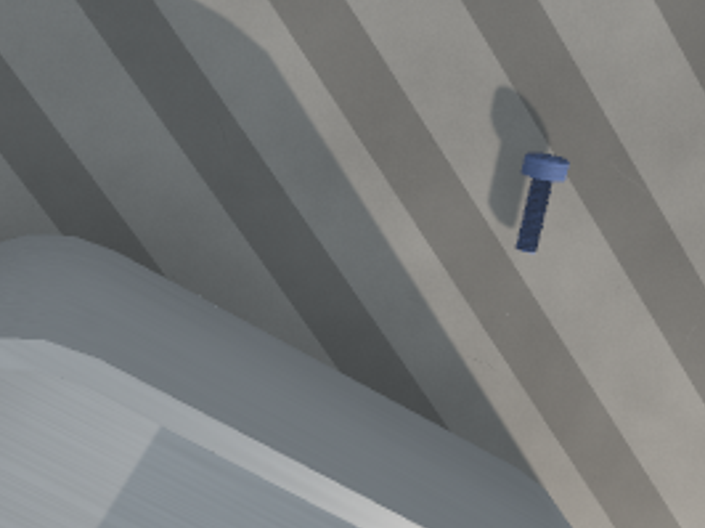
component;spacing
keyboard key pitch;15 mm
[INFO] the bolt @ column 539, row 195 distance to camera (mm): 297
